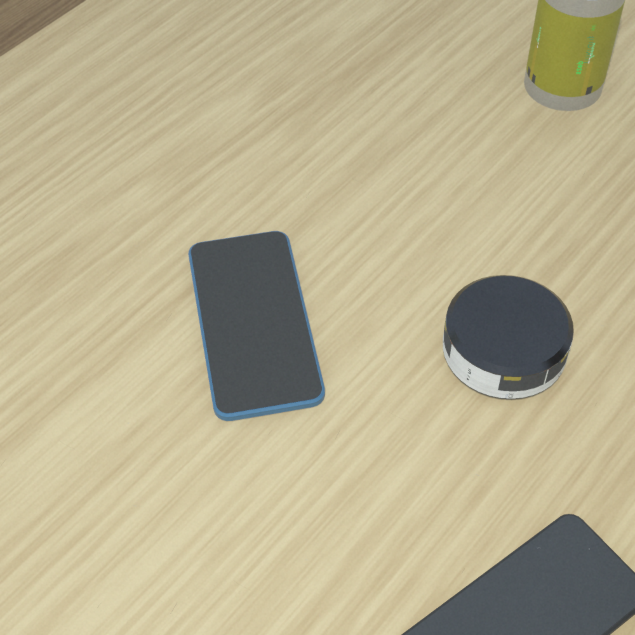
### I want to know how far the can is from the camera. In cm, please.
~72.6cm

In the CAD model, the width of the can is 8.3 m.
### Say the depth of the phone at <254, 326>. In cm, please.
~76.7cm

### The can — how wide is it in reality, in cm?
8.3 m can't be right. It looks like about 8.3cm.

